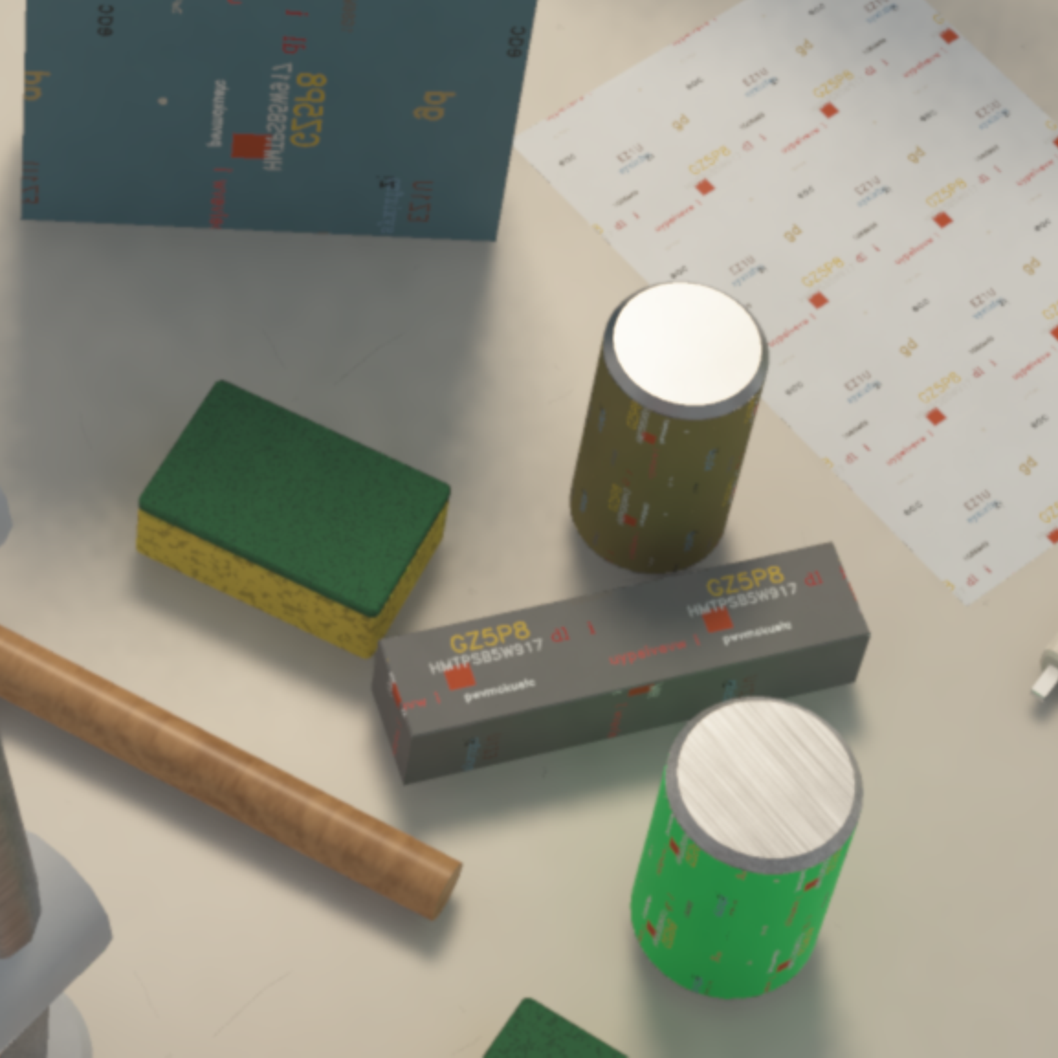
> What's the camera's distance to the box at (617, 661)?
1.66 meters
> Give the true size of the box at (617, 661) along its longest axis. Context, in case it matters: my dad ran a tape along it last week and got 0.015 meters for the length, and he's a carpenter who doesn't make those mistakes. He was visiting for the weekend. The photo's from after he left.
That 0.015 meters doesn't fit this picture. I'd estimate 0.2 meters.
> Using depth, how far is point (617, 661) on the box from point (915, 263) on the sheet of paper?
0.27 meters
